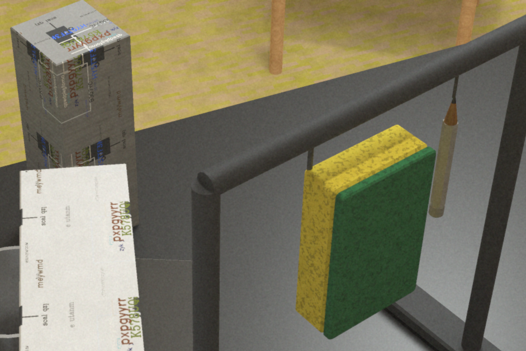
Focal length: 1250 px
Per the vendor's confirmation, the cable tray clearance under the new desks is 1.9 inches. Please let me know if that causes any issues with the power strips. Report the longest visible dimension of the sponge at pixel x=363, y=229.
4.6 inches

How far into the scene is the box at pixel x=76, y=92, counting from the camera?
35.8 inches

